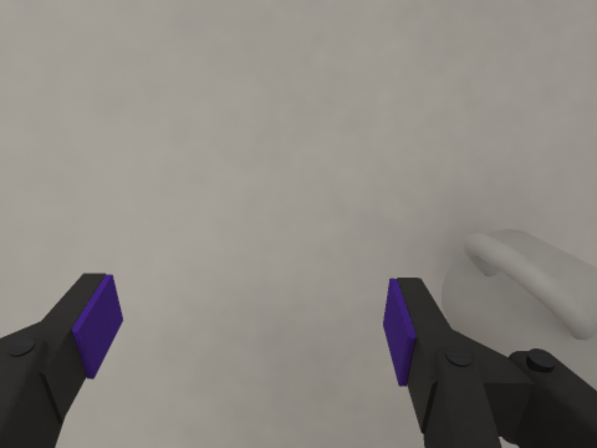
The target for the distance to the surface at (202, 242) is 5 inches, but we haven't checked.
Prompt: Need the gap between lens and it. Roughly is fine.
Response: 8 inches

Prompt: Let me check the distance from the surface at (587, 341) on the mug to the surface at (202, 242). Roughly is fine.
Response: 6 inches

